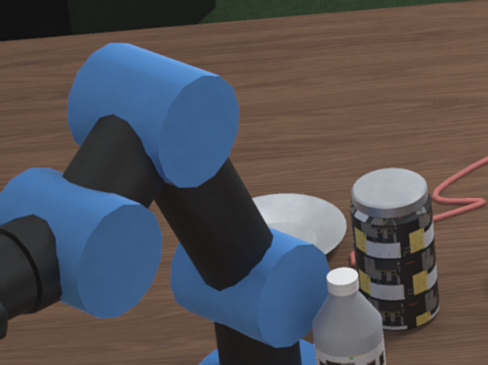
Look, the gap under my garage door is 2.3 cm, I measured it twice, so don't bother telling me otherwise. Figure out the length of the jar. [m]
0.17
